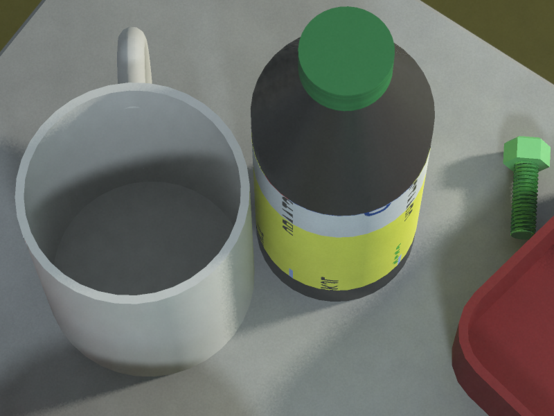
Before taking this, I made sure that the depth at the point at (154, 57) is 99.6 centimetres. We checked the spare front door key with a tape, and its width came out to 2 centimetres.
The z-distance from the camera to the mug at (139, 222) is 96.4 centimetres.
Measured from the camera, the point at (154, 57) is 99.6 centimetres away.
